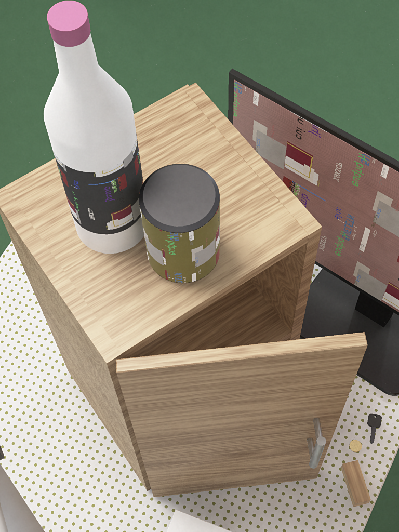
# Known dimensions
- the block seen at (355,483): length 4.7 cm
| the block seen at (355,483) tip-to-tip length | 4.7 cm |
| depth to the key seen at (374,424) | 102.1 cm |
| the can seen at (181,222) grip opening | 5.4 cm |
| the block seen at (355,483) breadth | 2.1 cm |
